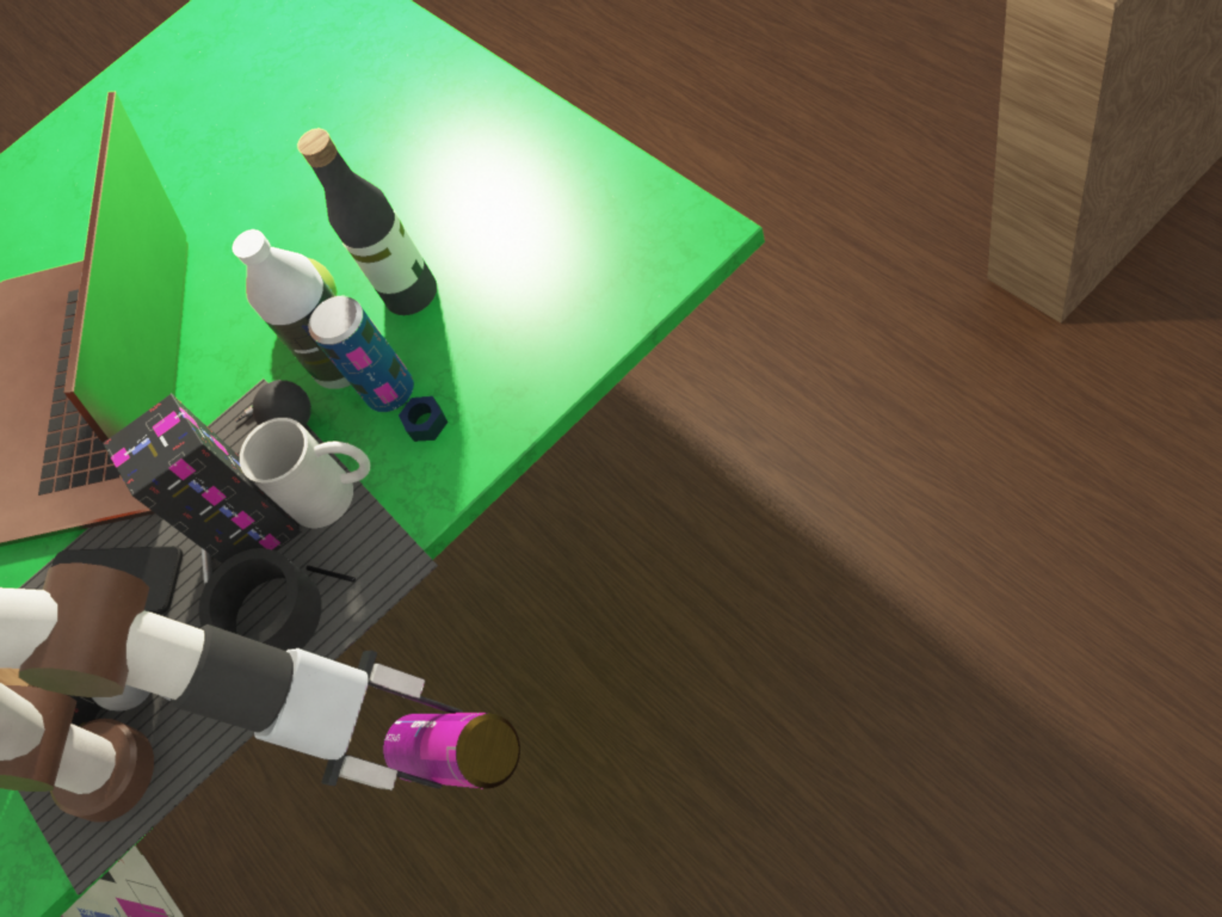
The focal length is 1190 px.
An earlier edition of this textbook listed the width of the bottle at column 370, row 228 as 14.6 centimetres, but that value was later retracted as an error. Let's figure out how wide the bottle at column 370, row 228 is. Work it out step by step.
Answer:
Depth ≈ 113.0 cm
Edge pixels: (339, 237), (389, 204)
Apparent size = √((389 - 339)² + (237 - 204)²) = 60 px
Real size = depth · apparent size / focal length = 113.0 · 60 / 1190 = 5.7 cm
